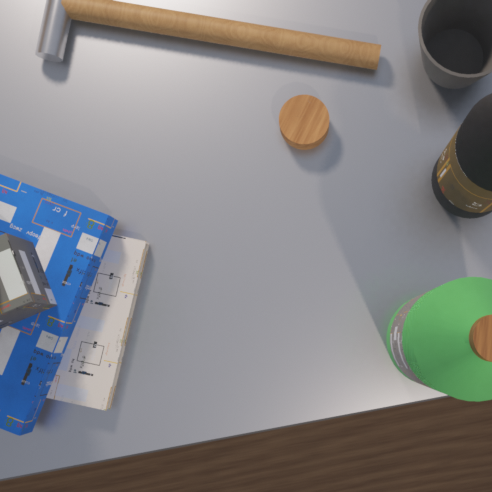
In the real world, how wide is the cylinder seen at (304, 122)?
around 4.8 cm
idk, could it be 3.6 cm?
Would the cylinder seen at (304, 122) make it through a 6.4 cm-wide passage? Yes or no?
yes
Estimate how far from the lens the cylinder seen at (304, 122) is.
around 85.3 cm
